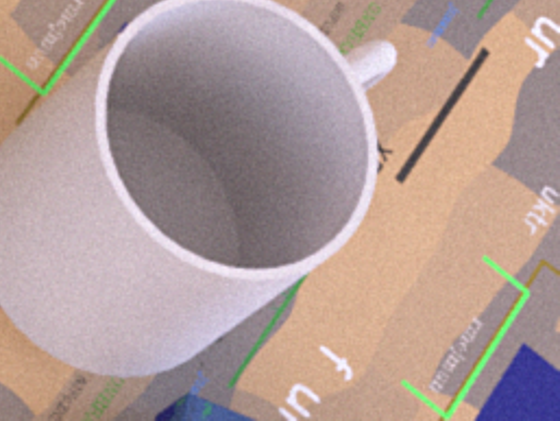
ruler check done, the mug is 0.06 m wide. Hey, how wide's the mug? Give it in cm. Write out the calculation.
Actual size = 6.0 cm (from the question)
So the width is 6.0 cm.
